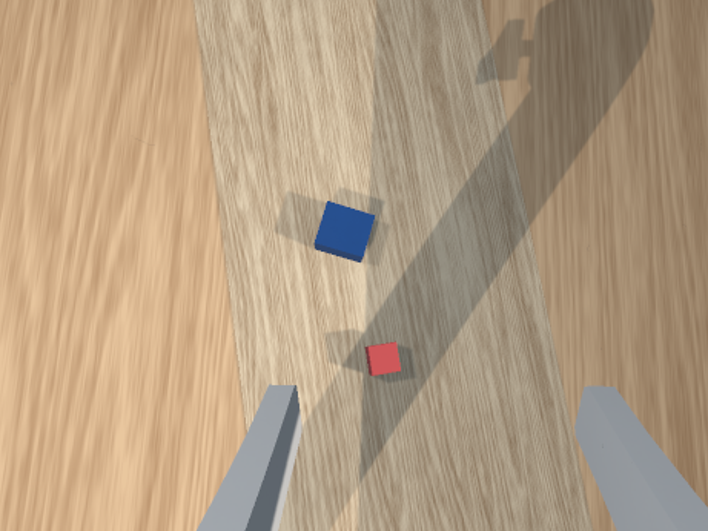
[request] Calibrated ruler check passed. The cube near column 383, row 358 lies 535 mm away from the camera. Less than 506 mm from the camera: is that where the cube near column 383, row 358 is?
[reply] nope
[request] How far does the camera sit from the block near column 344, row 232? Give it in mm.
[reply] 565
